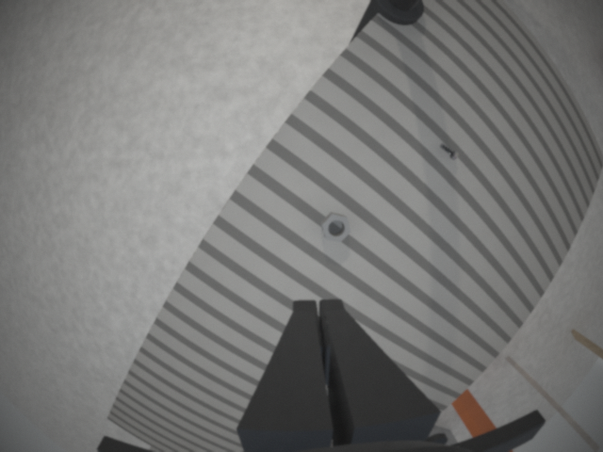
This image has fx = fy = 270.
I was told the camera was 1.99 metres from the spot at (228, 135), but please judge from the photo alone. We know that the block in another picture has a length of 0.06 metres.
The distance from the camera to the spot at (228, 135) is 1.16 metres.
